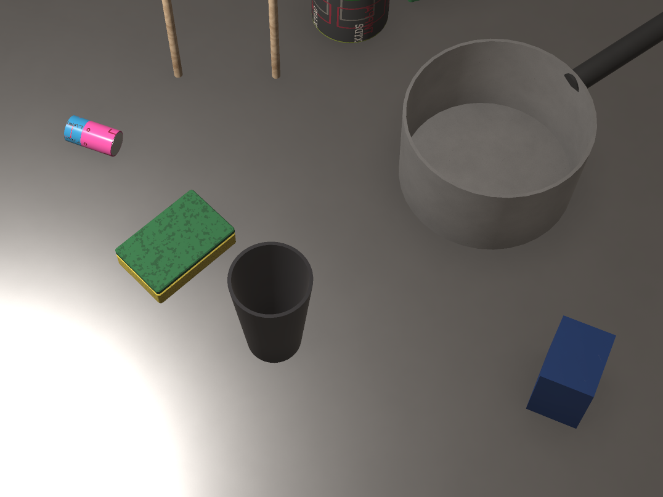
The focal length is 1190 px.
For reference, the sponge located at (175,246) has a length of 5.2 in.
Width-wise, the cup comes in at 3.5 in.
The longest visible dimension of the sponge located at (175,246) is 5.2 in.
